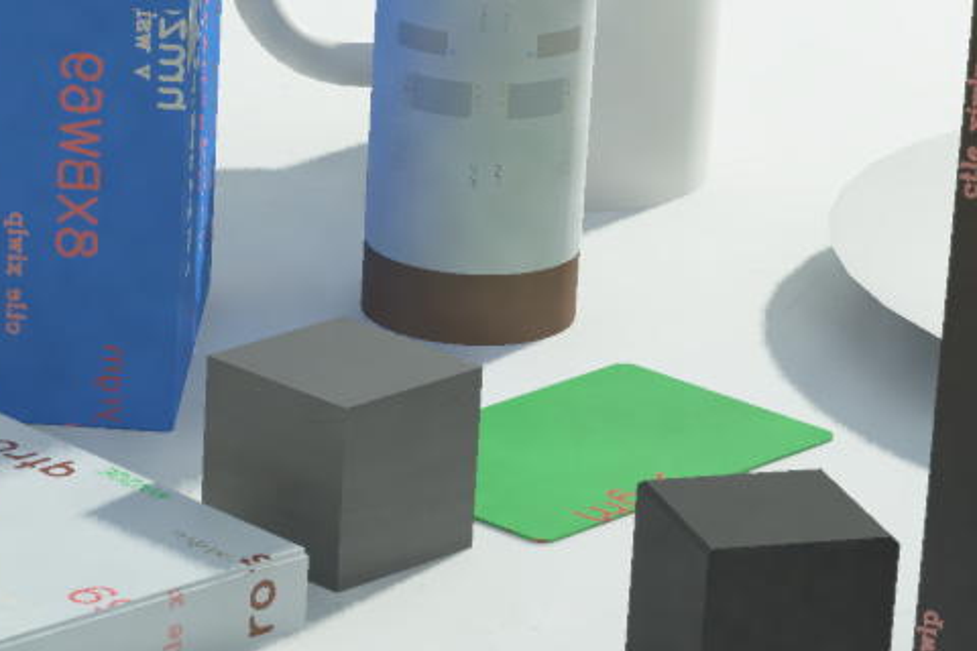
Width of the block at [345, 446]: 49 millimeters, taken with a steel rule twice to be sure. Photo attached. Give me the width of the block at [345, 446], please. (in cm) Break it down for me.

Real span ≈ 4.9 cm (as stated)
Answer: 4.9 cm
